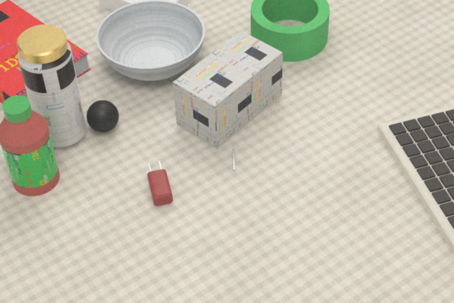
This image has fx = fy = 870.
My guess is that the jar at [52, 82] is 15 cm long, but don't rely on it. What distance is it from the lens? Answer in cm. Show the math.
Real span: about 15.3 cm
Edges: (37, 25), (67, 146)
Span in the image = sqrt((67 - 37)^2 + (146 - 25)^2) = 125 px
Depth = focal length * real span / span in the image = 870 * 15.3 / 125 = 106.5 cm
